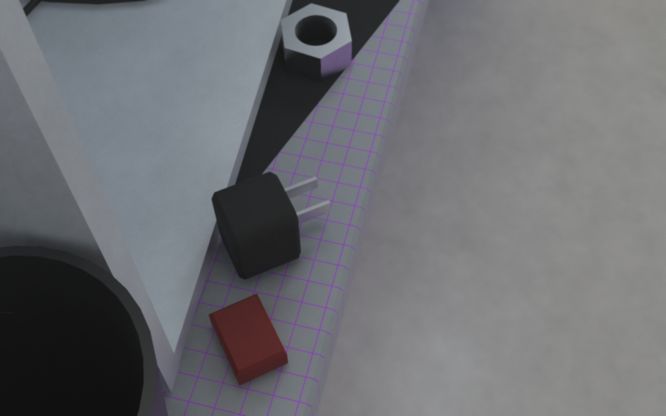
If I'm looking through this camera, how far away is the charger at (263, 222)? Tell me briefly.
The depth is 31.3 cm.
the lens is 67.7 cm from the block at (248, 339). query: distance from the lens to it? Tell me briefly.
It's 67.7 cm, as stated.
